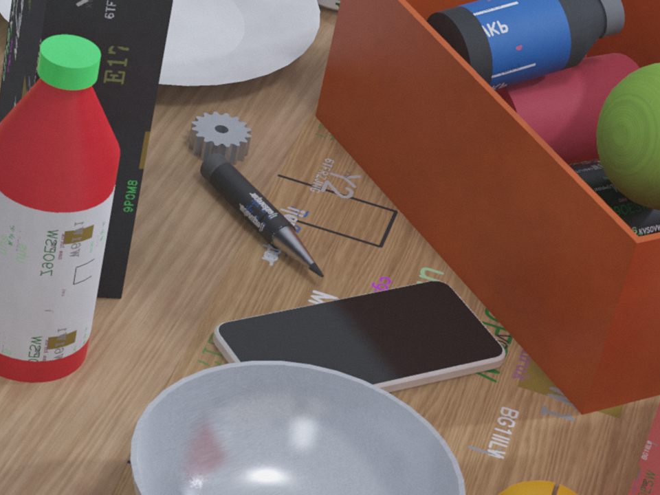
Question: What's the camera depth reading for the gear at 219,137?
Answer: about 1.53 m

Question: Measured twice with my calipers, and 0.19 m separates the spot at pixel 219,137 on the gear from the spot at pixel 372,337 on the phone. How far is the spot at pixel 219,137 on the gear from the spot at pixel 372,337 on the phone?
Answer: 0.19 m

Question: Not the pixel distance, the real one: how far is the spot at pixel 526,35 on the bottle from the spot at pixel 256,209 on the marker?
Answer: about 0.19 m

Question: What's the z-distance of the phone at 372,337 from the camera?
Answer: about 1.4 m

